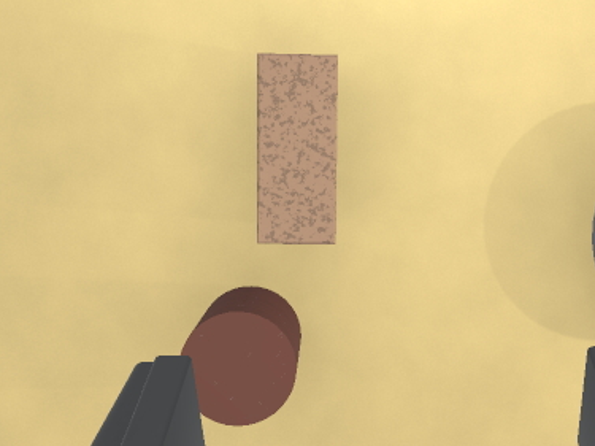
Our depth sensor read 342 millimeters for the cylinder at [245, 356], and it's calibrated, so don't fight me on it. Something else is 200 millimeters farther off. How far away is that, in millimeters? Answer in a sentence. It works out to 542 millimeters.
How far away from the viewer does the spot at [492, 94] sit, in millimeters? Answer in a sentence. In camera coordinates, the spot at [492, 94] has a depth of 381 millimeters.
